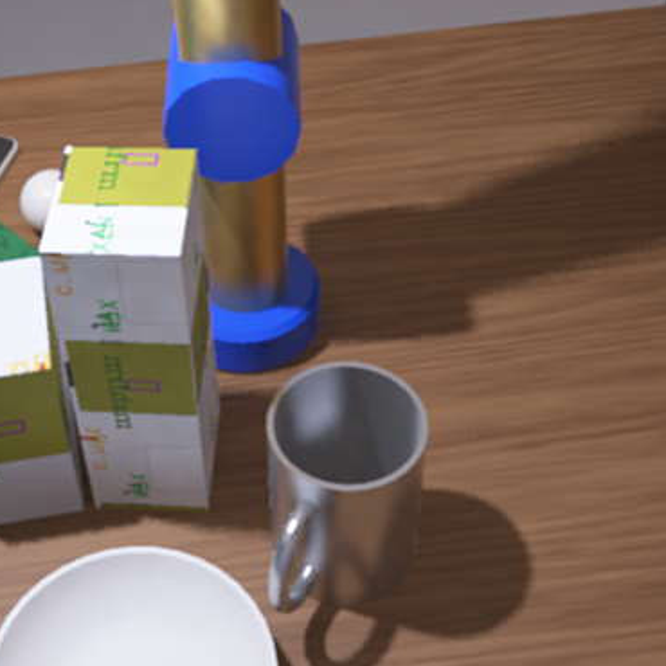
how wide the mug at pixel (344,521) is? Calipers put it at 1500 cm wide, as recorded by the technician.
That 1500 cm doesn't fit this picture. I'd estimate 7.3 cm.
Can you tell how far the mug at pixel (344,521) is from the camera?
Looks like 61 cm.
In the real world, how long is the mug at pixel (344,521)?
I'd say 12.7 cm.
